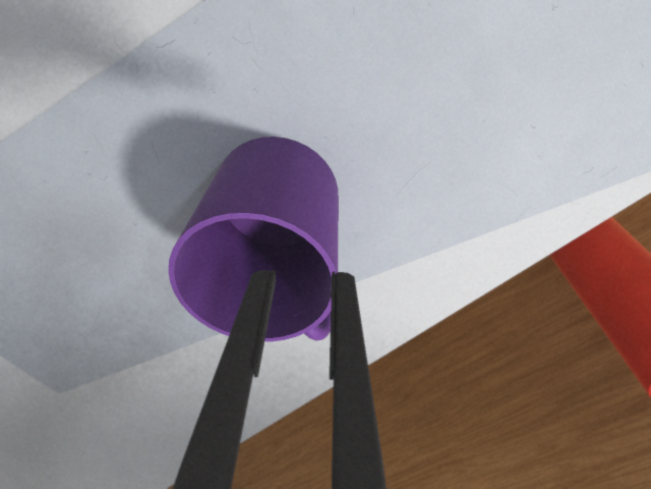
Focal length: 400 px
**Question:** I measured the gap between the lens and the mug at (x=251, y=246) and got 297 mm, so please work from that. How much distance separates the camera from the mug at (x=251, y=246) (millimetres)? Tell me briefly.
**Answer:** The depth of the mug at (x=251, y=246) is 297 mm.

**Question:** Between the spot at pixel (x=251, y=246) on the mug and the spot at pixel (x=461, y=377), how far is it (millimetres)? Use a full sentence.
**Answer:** The direct distance between the spot at pixel (x=251, y=246) on the mug and the spot at pixel (x=461, y=377) works out to 573 mm.

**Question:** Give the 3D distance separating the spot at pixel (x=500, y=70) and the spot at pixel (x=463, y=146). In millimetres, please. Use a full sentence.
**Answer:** The Euclidean distance from the spot at pixel (x=500, y=70) to the spot at pixel (x=463, y=146) measures 48 mm.

